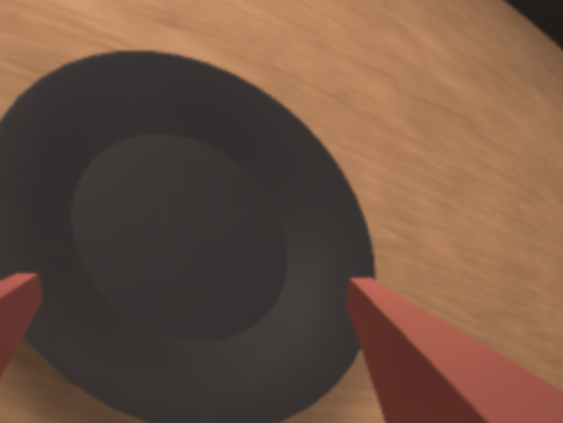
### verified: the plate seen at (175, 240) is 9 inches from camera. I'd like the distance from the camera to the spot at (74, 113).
9 inches

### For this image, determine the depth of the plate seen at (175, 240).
9 inches

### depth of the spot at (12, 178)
7 inches

